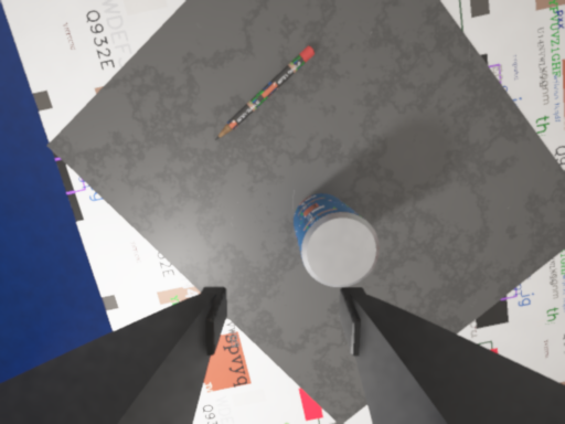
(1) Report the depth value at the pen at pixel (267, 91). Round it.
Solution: 35 cm from the camera.
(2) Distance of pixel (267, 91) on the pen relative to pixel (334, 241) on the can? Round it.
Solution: Around 18 cm.
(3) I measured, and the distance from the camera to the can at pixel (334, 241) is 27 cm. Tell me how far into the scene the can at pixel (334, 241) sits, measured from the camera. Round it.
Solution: The stated value is 27 cm.
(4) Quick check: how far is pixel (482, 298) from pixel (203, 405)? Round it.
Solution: 38 cm
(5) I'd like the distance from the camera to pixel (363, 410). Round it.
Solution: The camera is 44 cm from pixel (363, 410).
